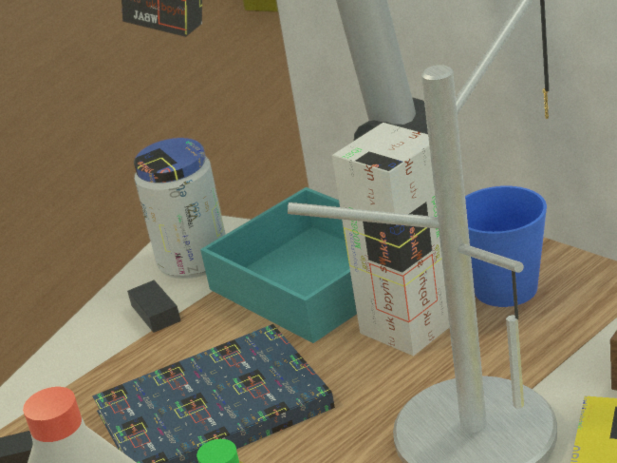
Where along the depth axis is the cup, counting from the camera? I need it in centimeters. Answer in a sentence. Measured from the camera, the cup is 118 cm away.
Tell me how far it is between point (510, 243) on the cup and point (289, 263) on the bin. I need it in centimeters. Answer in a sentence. Between point (510, 243) on the cup and point (289, 263) on the bin, the distance is 27.5 cm.
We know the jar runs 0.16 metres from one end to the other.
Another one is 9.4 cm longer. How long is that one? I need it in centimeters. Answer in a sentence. That comes to 25.4 cm.
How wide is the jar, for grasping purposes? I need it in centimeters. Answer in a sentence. Edge to edge, the jar spans 8.6 cm.
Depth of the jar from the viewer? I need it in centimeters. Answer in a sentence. The jar has a depth from the camera of 140.6 cm.
